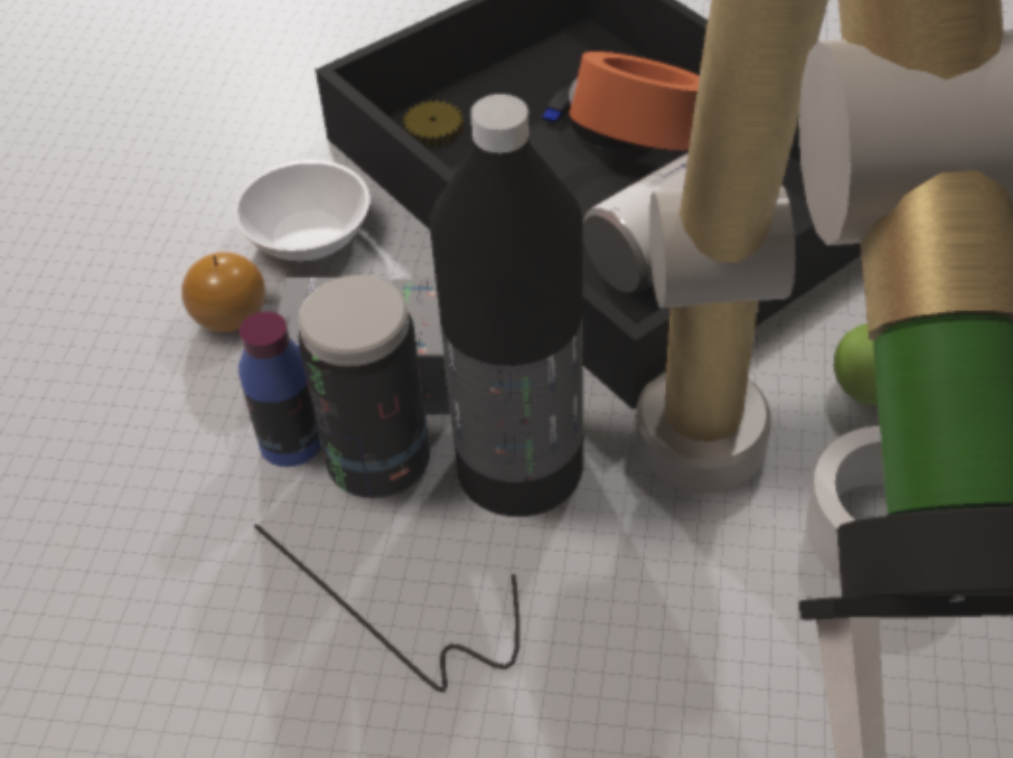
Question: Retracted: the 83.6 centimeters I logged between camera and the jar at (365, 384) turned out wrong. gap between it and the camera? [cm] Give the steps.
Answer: True size: about 6.8 cm
Edge pixels: (310, 394), (419, 379)
Size in pixels = sqrt((419 - 310)^2 + (394 - 379)^2) = 110 px
Focal length: about 1380 px
Depth = focal length * true size / size in pixels = 1380 * 6.8 / 110 = 85.3 cm
